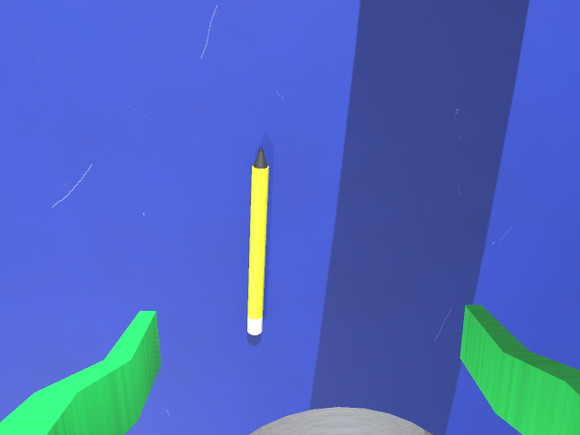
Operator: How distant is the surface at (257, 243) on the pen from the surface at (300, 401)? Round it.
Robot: Somewhere around 0.13 meters.
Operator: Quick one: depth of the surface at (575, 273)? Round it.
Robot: The surface at (575, 273) sits about 0.34 meters away.
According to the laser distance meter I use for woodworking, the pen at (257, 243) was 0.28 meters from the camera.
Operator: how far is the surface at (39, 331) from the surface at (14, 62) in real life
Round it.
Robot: I get 0.15 meters.
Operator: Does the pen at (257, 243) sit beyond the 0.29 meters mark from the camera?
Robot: no
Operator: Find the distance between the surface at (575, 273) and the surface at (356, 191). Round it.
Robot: I get 0.17 meters.
